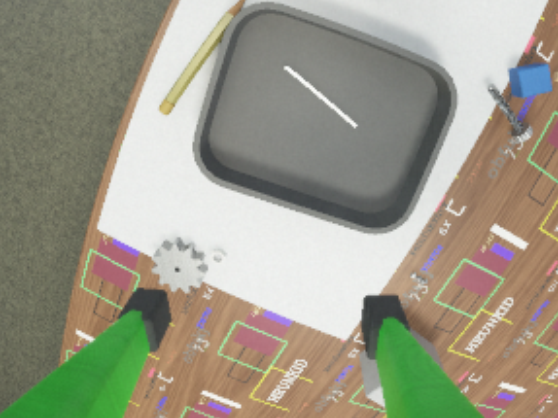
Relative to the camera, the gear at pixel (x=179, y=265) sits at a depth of 35 centimeters.
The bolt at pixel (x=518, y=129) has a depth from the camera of 28 centimeters.
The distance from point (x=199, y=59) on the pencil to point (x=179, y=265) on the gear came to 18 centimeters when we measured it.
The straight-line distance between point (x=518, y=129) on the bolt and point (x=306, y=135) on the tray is 18 centimeters.
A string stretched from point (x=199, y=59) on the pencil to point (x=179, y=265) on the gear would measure 18 centimeters.
